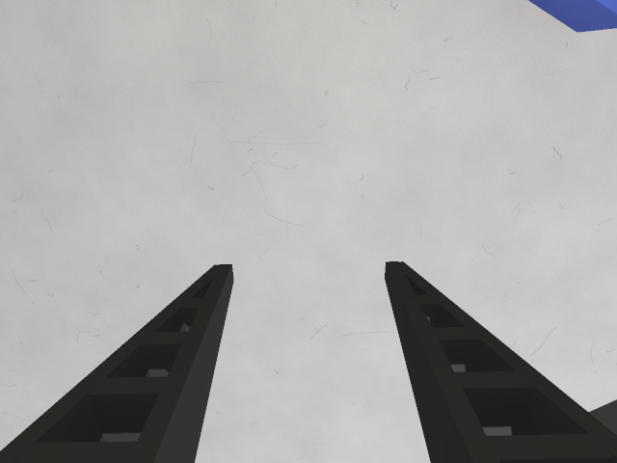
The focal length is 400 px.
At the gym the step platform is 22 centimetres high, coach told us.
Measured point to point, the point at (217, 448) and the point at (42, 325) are 14.4 centimetres apart.
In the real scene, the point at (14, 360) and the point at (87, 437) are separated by 26.4 centimetres, point to point.
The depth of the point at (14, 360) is 26.5 centimetres.
